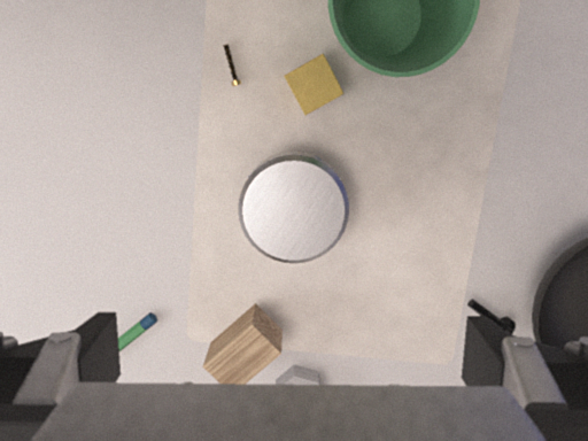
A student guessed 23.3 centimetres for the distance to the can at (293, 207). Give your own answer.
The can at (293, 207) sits 40.3 centimetres from the camera.
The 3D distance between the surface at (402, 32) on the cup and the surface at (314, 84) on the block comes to 8.2 centimetres.
